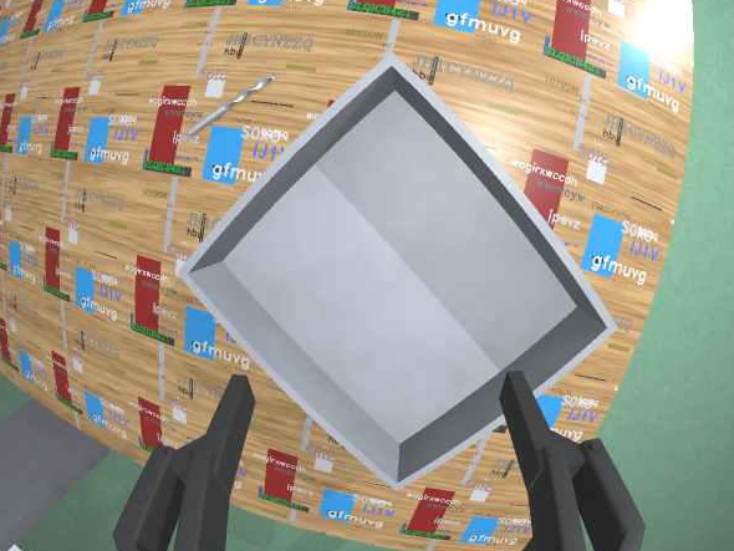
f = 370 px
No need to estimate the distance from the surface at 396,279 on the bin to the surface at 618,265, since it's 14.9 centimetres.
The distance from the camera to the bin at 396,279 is 22.3 centimetres.
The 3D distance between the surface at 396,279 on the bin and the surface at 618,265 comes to 14.9 centimetres.
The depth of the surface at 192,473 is 7.6 centimetres.
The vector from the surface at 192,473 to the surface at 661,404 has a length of 125.7 centimetres.
